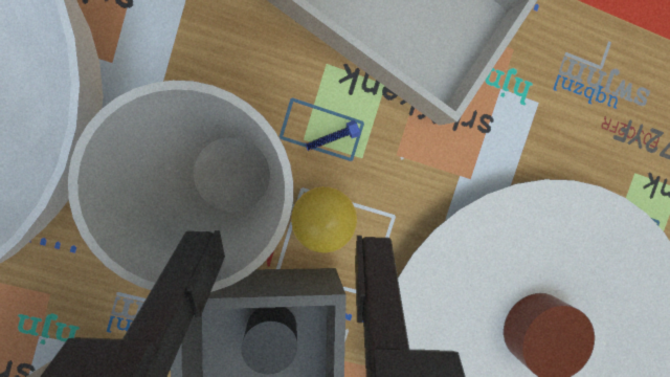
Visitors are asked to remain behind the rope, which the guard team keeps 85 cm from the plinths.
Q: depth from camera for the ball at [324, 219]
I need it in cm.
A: About 19.3 cm.
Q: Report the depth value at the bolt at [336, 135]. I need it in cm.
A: About 22.2 cm.
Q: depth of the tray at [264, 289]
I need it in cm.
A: About 19.7 cm.
